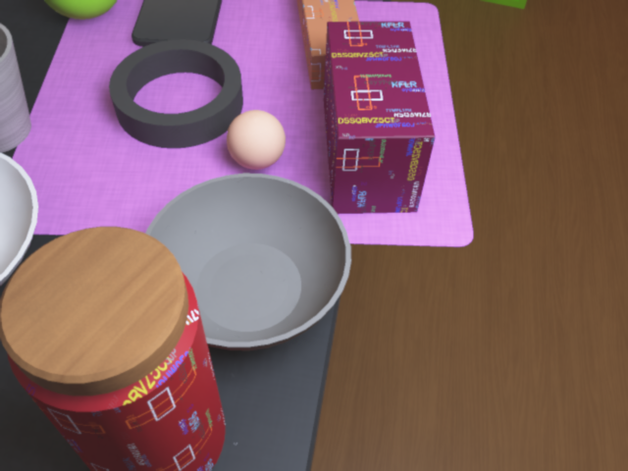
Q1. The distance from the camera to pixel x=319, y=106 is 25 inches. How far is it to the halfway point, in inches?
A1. 12.5

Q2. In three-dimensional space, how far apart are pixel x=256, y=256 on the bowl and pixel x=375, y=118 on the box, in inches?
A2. 5.6

